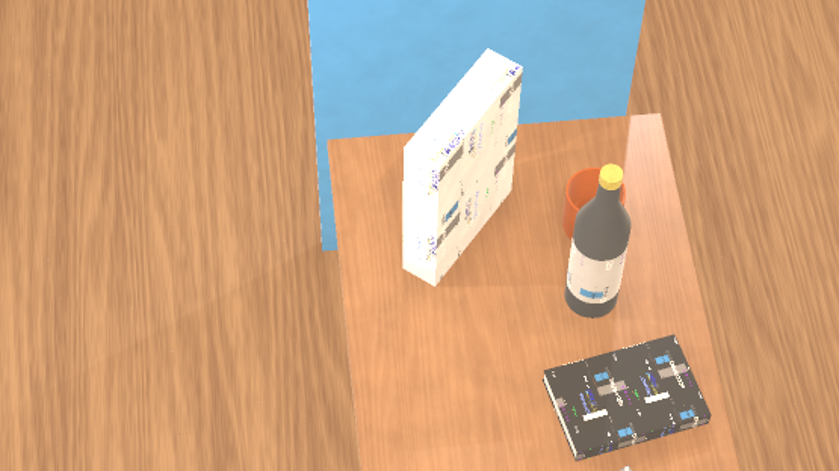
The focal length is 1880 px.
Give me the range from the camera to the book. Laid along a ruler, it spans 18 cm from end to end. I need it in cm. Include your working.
Actual size = 18.0 cm, as given
Edge pixels: (557, 416), (693, 377)
Size in pixels = √((693 − 557)² + (416 − 377)²) = 141 px
Depth = focal length × actual size ÷ size in pixels = 1880 × 18.0 ÷ 141 = 240.0 cm
